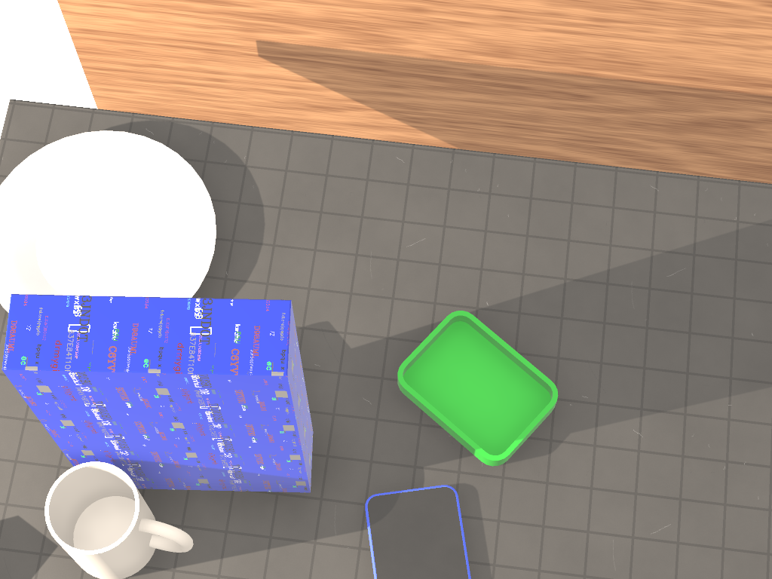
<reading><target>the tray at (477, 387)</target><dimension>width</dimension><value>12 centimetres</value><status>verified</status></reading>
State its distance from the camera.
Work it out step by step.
Real span ≈ 12.0 cm (given)
Endpoints: (424, 341), (531, 434)
Span in pixels = √((531 - 424)² + (434 - 341)²) = 142 px
Focal length ≈ 1530 px
Depth = focal length × real span / span in pixels = 1530 × 12.0 / 142 = 129.3 cm
